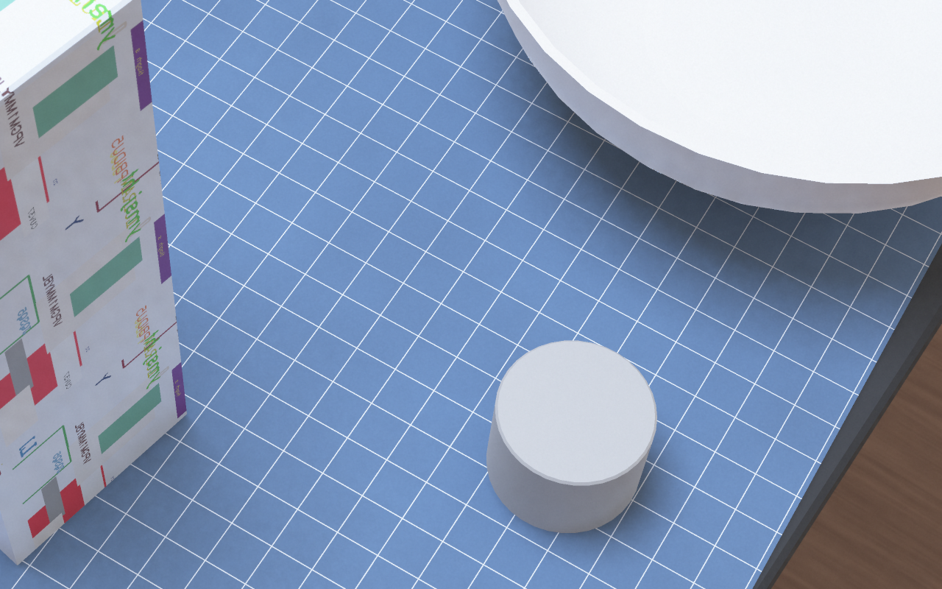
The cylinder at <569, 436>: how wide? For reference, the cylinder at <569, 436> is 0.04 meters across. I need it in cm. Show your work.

True span ≈ 4.0 cm (your figure)
So the width is 4.0 cm.
